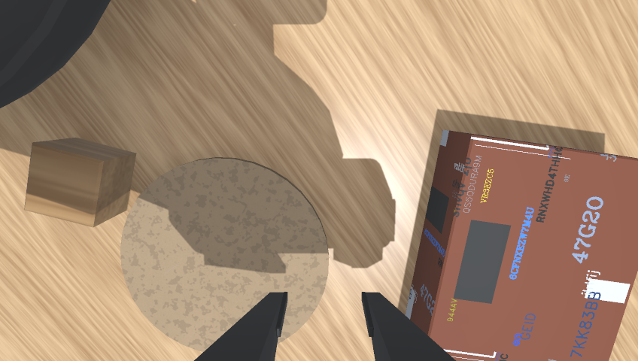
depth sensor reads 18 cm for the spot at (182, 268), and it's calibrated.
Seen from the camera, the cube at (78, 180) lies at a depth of 15 cm.
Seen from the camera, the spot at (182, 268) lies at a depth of 18 cm.
